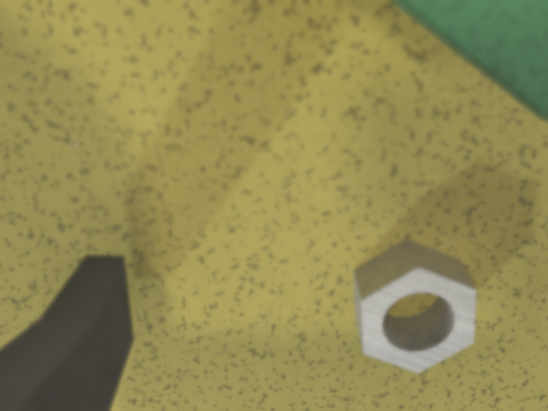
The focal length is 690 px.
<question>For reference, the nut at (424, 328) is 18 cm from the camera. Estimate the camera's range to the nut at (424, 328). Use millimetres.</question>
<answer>180</answer>
